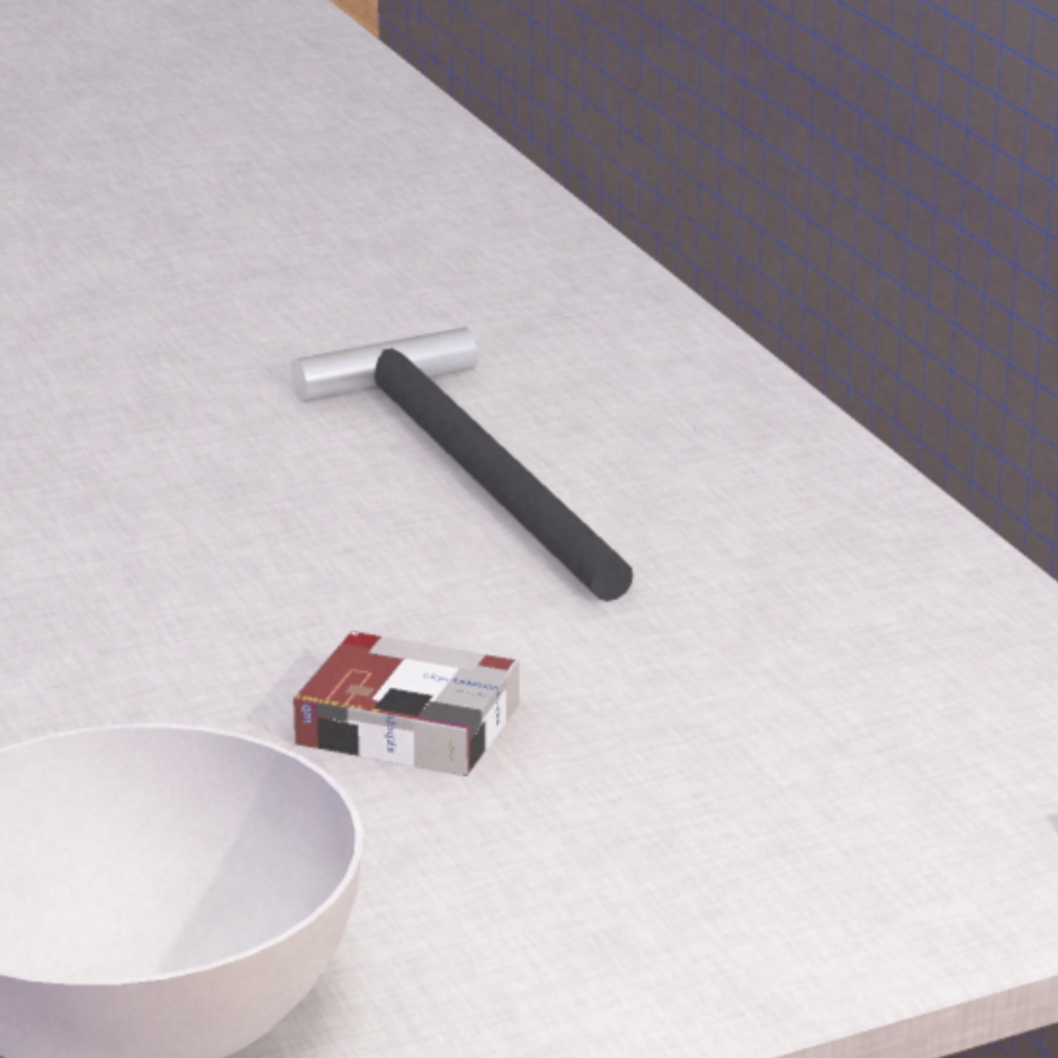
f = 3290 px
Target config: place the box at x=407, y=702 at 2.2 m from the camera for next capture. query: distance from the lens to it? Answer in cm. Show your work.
True span ≈ 9.9 cm
Opposite edges: (306, 684), (506, 720)
Apparent span = √((506 − 306)² + (720 − 684)²) = 203 px
Depth = focal length × true span ÷ apparent span = 3290 × 9.9 ÷ 203 = 160.4 cm
